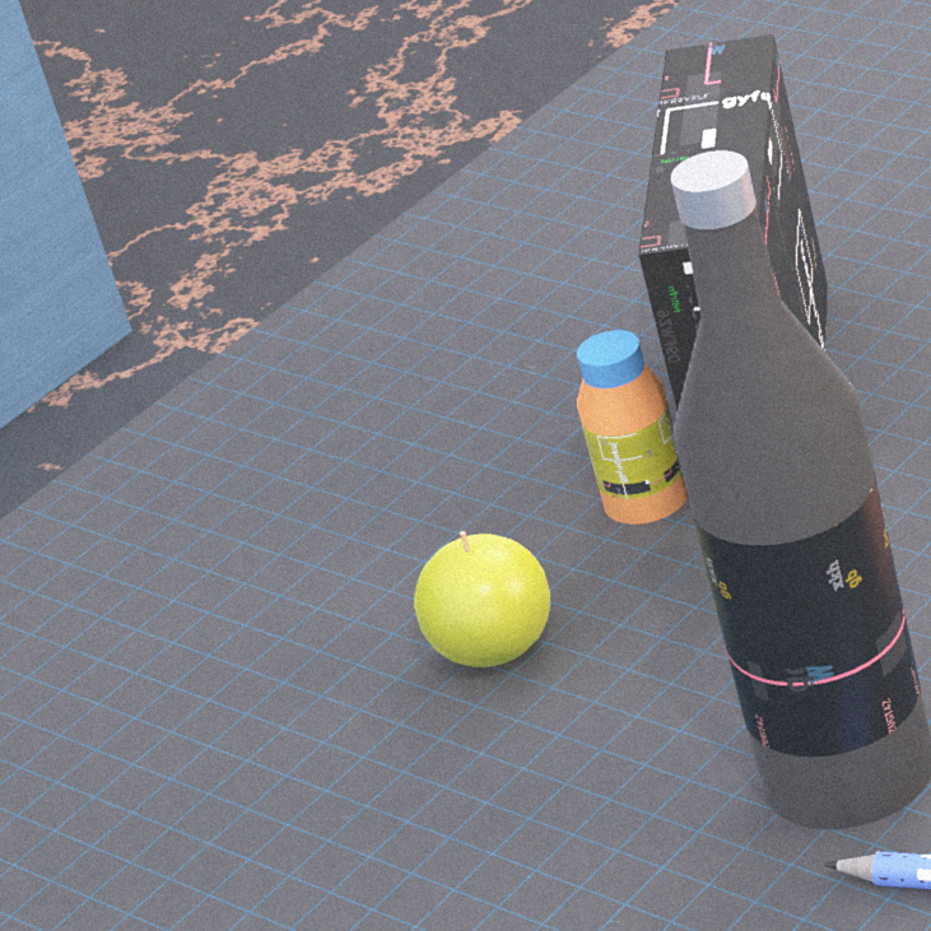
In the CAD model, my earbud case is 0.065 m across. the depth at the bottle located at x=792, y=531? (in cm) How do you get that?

Actual size ≈ 7.5 cm
Edges: (691, 511), (872, 467)
Size in pixels = sqrt((872 - 691)^2 + (511 - 467)^2) = 186 px
Focal length ≈ 3550 px
Distance from the camera = focal length * actual size / size in pixels = 3550 * 7.5 / 186 = 143.1 cm
